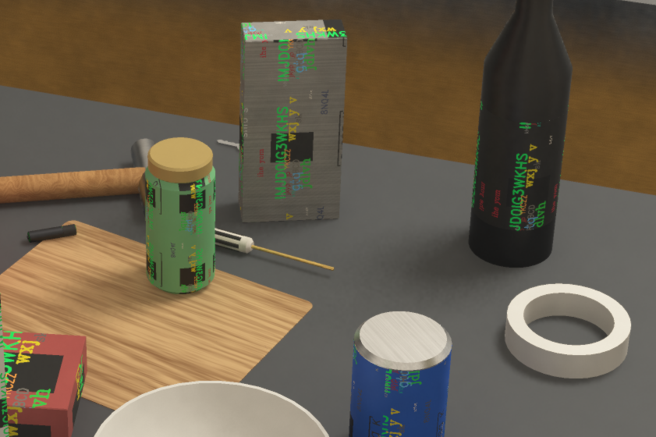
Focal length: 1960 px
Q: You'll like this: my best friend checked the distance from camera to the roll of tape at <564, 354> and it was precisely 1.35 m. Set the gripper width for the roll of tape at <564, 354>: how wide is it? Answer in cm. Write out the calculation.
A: Distance from the camera ≈ 135.0 cm, as given
Edges: (506, 322), (628, 339)
Span in the image = √((628 - 506)² + (339 - 322)²) = 123 px
Physical span = distance from the camera × span in the image / focal length = 135.0 × 123 / 1960 = 8.5 cm
